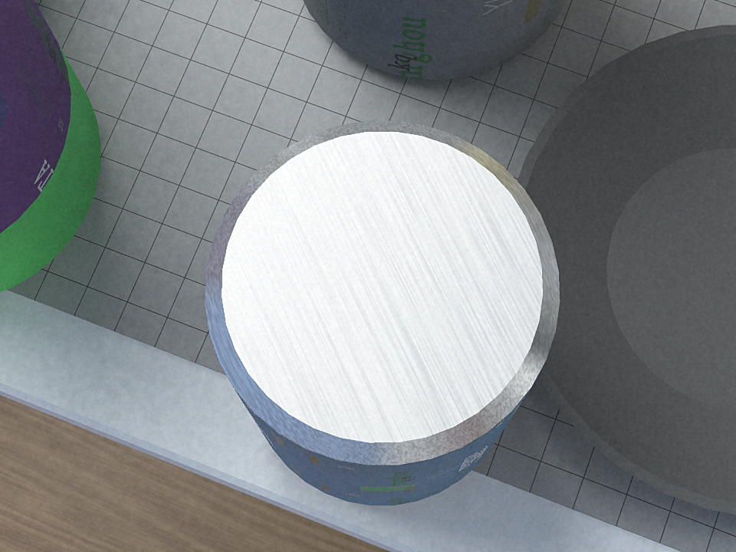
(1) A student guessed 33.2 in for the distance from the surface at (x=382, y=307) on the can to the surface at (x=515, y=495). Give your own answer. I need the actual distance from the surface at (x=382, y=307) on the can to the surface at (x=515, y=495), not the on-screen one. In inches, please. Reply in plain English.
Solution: 4.8 in
